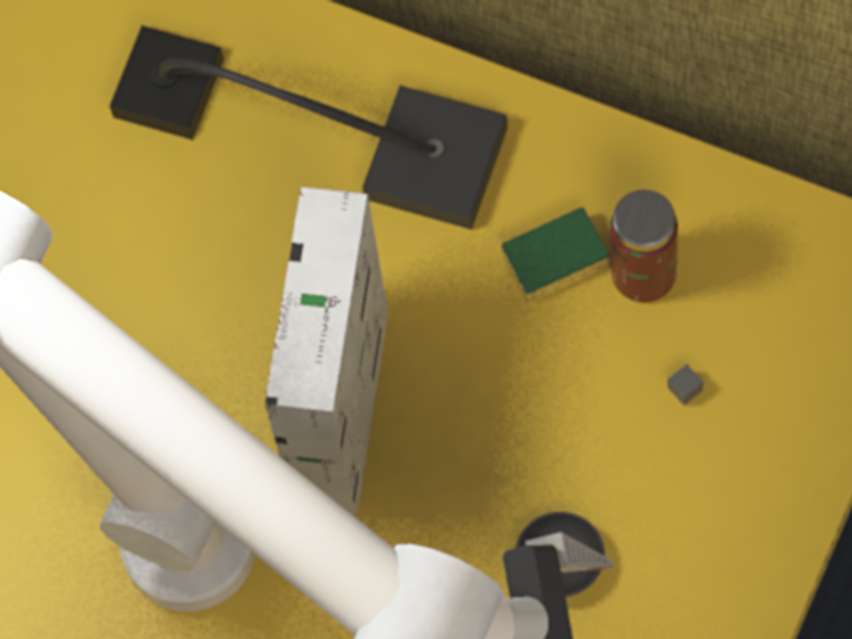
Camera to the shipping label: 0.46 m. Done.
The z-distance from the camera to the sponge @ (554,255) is 3.33 m.
